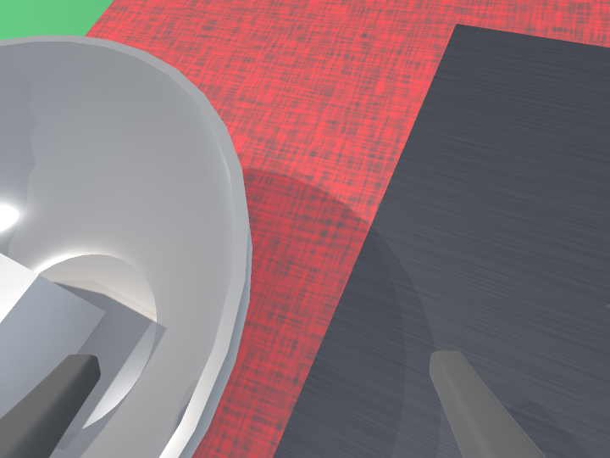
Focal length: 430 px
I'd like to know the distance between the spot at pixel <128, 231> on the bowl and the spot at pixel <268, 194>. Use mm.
57

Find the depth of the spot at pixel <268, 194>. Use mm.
175

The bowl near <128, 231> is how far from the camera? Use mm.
167

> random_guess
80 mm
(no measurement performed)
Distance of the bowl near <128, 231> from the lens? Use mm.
167

